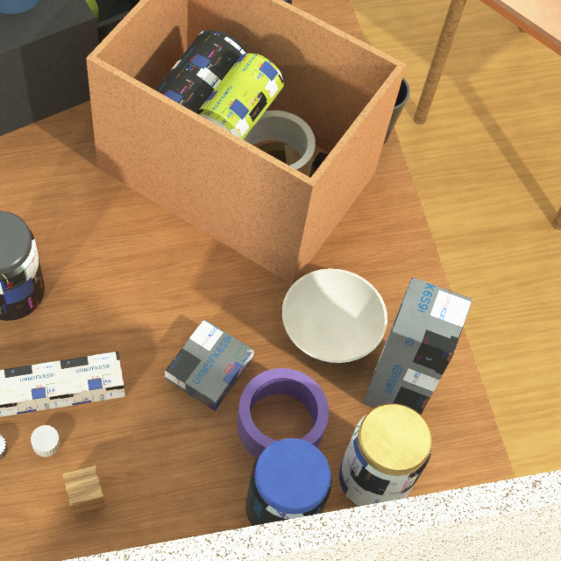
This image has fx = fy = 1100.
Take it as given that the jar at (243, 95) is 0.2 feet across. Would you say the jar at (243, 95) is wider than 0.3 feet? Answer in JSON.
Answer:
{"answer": false}
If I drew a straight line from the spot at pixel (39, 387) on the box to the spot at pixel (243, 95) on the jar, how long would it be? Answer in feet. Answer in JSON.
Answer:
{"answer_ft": 1.3}
